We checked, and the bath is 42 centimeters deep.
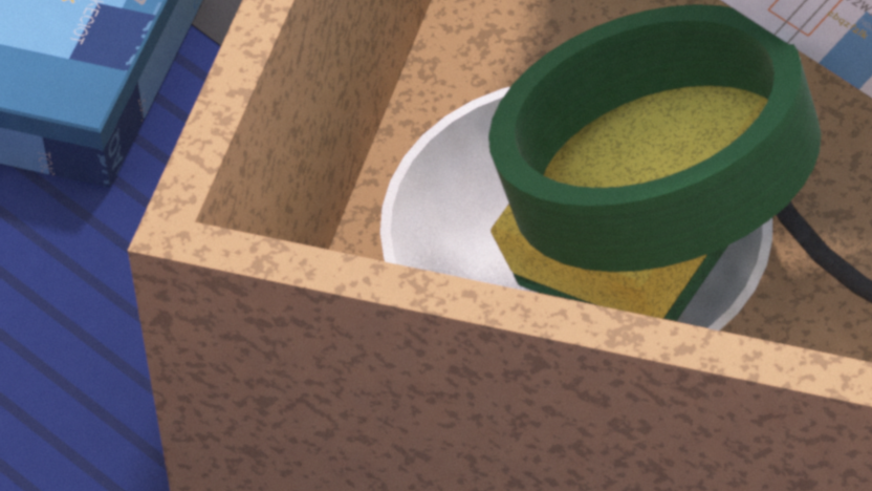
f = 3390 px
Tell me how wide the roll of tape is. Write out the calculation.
Depth ≈ 94.4 cm
Opposite edges: (505, 195), (806, 81)
Size in pixels = √((806 - 505)² + (195 - 81)²) = 322 px
Physical size = depth × size in pixels / focal length = 94.4 × 322 / 3390 = 9.0 cm
